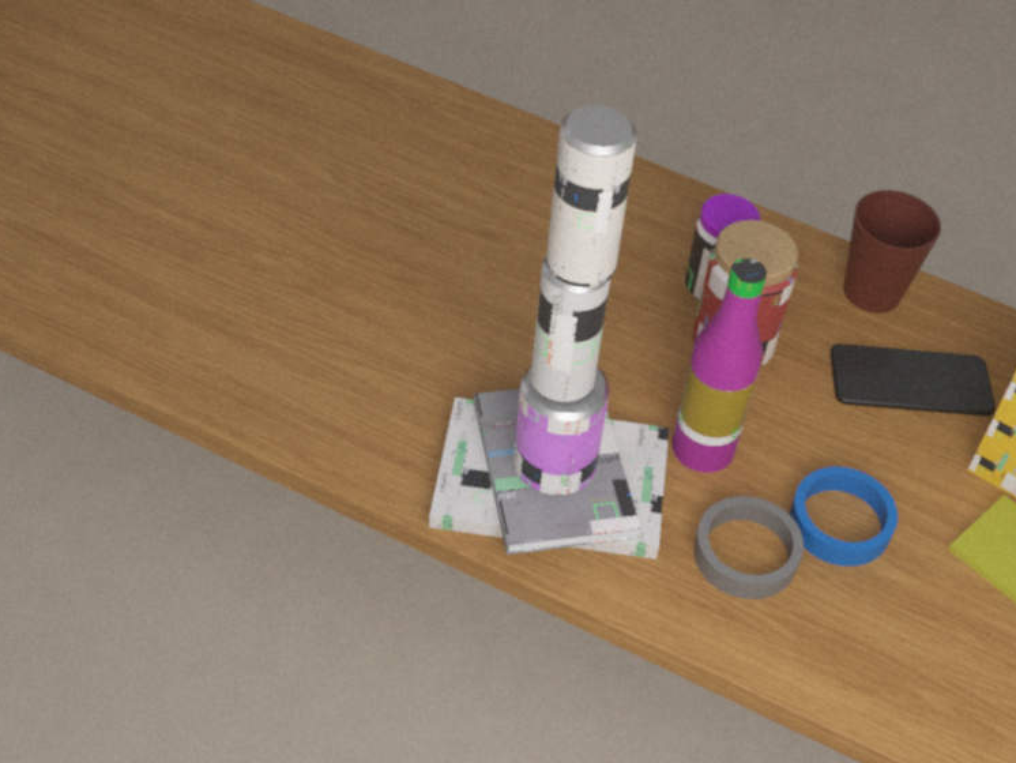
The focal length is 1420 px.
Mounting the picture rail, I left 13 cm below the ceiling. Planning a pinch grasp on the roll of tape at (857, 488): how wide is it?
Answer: 9.3 cm
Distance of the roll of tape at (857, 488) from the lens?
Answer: 131.7 cm
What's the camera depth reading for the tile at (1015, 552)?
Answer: 129.4 cm
